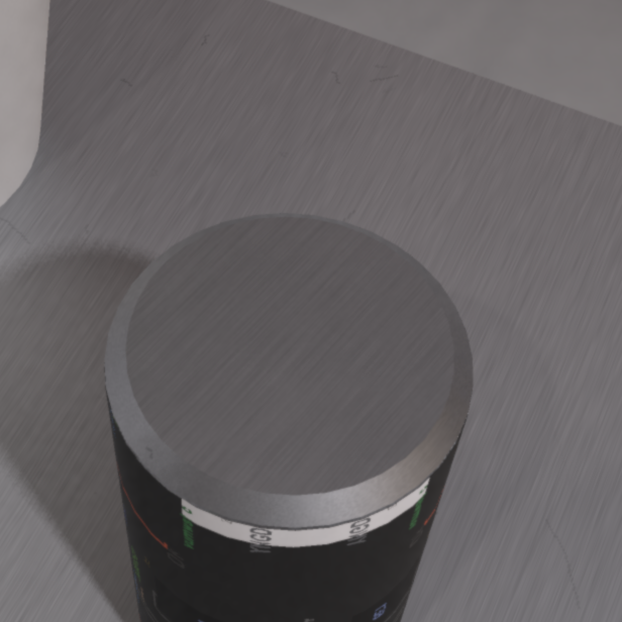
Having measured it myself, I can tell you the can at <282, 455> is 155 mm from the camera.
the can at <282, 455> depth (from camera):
155 mm
